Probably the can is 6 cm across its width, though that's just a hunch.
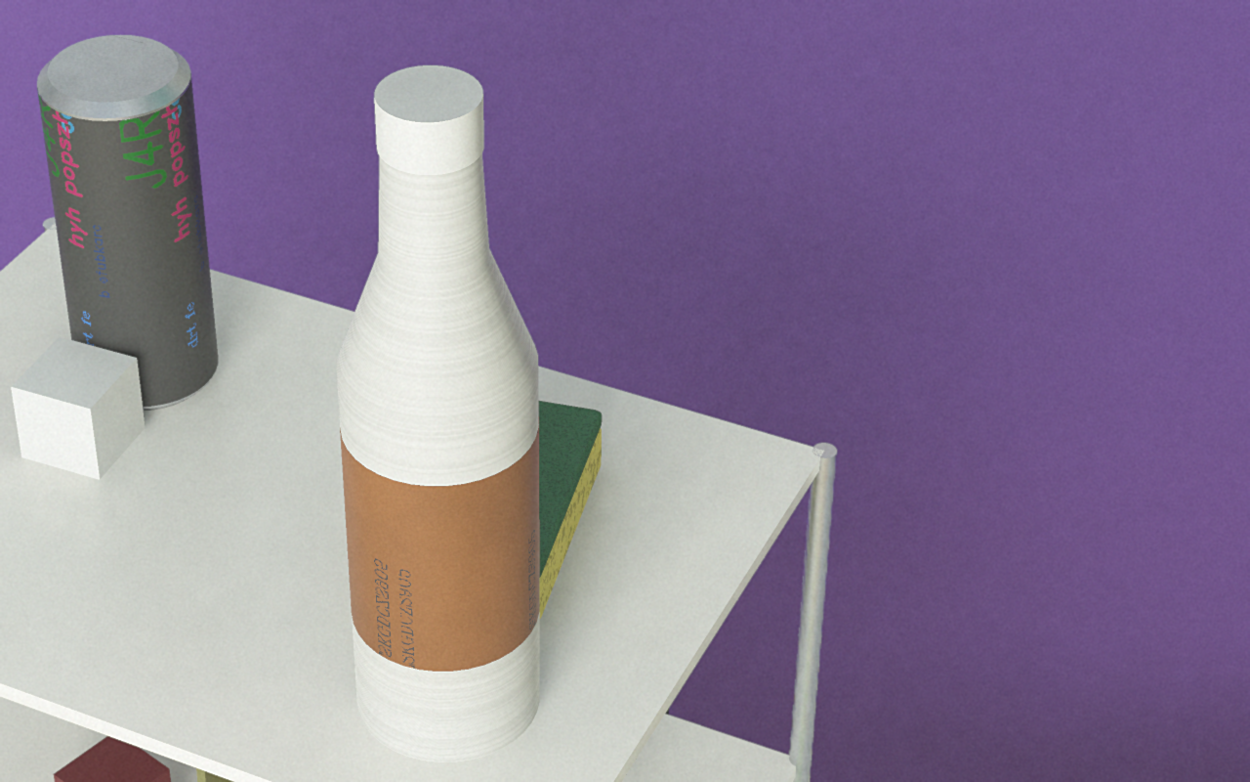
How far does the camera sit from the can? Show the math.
True size ~ 5.2 cm
Edges: (57, 232), (203, 213)
Size in pixels = sqrt((203 - 57)**2 + (232 - 213)**2) = 147 px
Focal length ~ 2700 px
Depth = focal length * true size / size in pixels = 2700 * 5.2 / 147 = 95.5 cm
